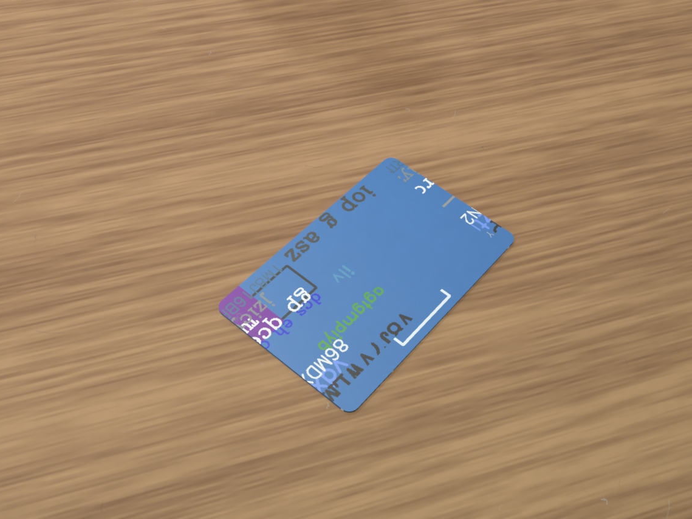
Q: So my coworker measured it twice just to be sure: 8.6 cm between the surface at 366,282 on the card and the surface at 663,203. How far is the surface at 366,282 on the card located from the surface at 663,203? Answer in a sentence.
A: The direct distance between the surface at 366,282 on the card and the surface at 663,203 works out to 8.6 cm.
